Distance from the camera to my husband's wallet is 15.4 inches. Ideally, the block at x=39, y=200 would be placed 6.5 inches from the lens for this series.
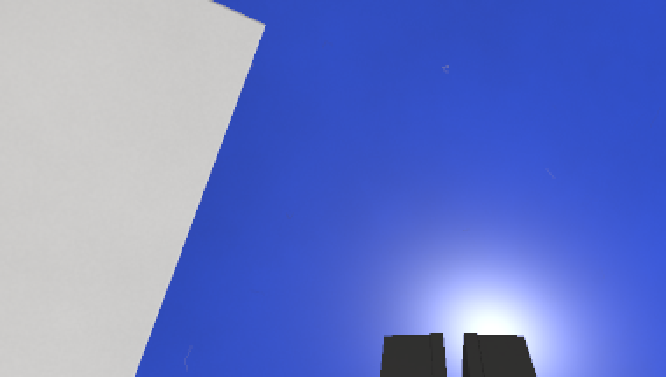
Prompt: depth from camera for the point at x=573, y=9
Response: 9.9 inches

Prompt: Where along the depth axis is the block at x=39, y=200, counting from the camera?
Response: 5.8 inches

